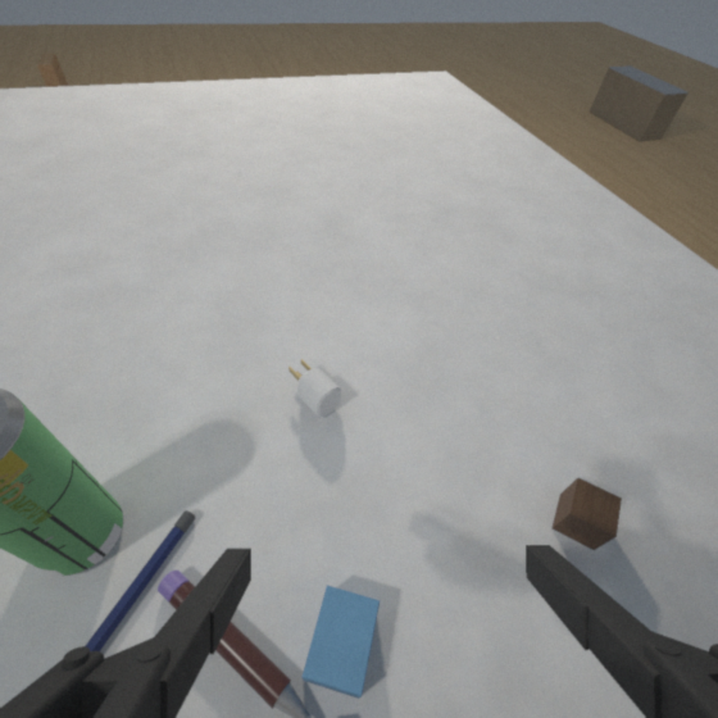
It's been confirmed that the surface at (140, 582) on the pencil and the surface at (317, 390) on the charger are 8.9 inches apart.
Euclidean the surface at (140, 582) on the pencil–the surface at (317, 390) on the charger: 8.9 inches
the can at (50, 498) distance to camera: 11.1 inches
